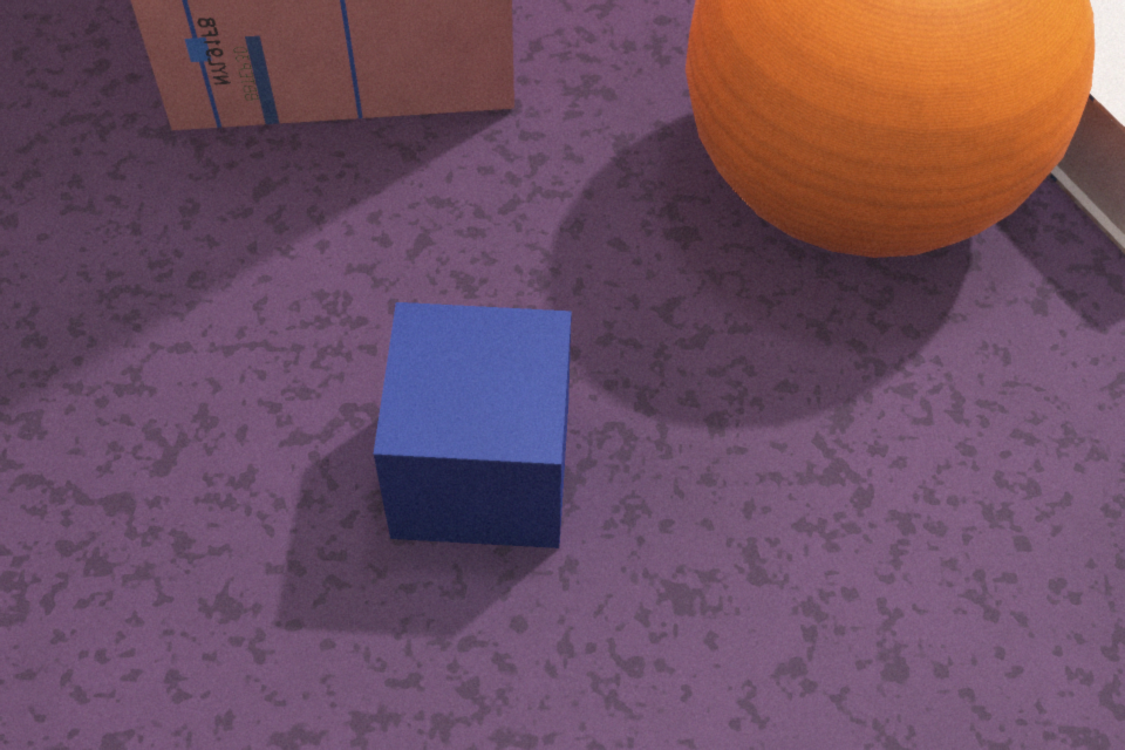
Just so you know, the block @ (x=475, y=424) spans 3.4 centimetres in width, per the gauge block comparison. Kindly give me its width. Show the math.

Physical size ~ 3.4 cm, as given
Answer: 3.4 cm
